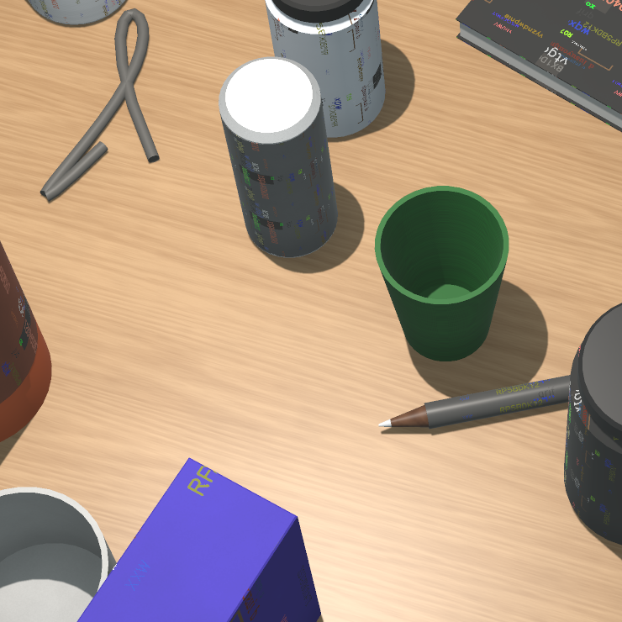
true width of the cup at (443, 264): 2.6 inches
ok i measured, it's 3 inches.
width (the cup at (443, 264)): 3 inches
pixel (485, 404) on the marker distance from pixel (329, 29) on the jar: 9.8 inches
